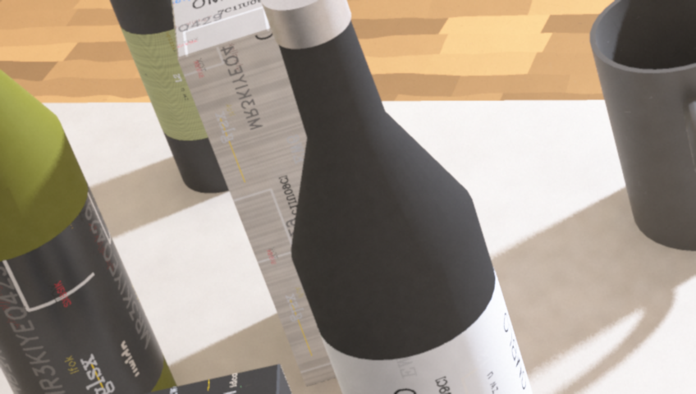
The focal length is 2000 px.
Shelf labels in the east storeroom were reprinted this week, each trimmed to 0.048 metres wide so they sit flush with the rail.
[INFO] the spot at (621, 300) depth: 1.011 metres.
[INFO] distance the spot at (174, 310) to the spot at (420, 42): 1.441 metres.
